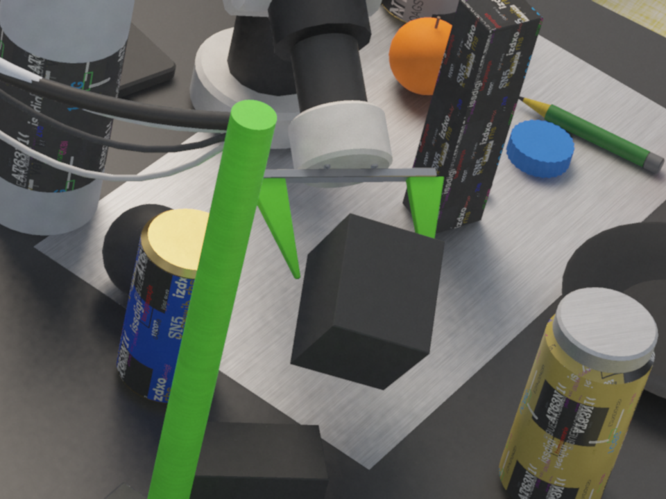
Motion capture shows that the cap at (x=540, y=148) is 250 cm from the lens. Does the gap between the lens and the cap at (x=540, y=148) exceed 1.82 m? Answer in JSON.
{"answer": true}
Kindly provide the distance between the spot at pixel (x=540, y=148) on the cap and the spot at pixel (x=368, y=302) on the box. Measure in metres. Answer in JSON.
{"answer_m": 0.48}
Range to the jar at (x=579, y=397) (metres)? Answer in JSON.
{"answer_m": 2.07}
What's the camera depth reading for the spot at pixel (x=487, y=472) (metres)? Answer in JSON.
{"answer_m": 2.19}
